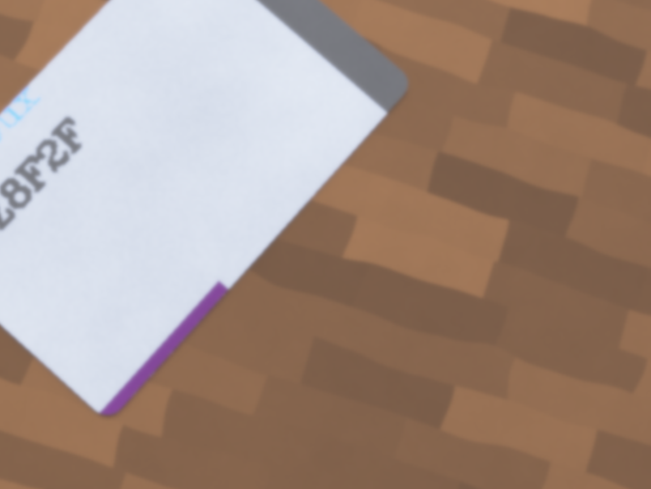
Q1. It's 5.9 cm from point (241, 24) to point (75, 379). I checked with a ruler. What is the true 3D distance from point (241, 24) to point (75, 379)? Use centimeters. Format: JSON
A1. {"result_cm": 5.9}

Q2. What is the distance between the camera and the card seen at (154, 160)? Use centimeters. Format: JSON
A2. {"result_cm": 22.6}

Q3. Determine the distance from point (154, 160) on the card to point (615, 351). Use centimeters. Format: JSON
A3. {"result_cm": 7.4}

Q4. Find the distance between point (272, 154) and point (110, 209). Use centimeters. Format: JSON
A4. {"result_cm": 2.6}

